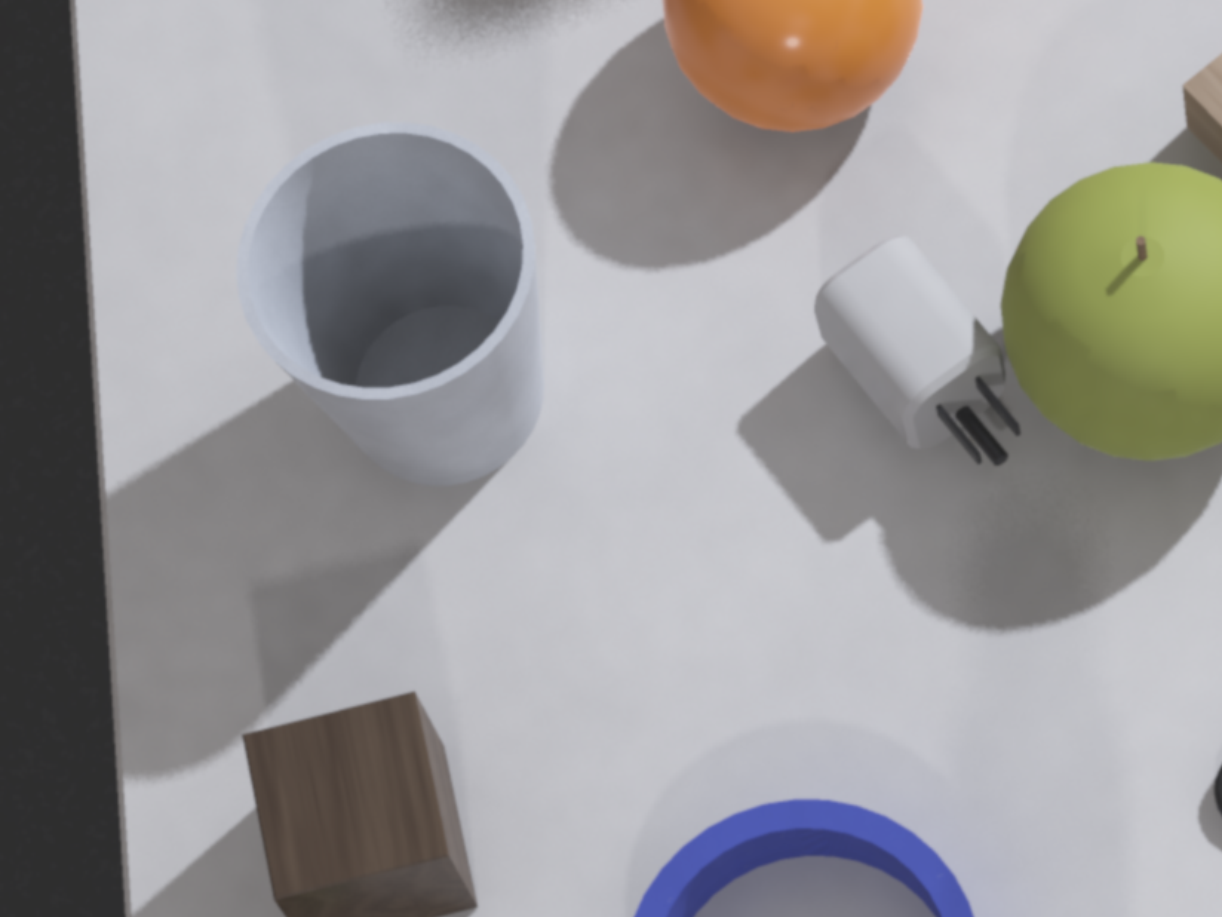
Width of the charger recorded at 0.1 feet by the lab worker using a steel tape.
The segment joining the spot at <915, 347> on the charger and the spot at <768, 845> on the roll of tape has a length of 0.4 feet.
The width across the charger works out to 0.1 feet.
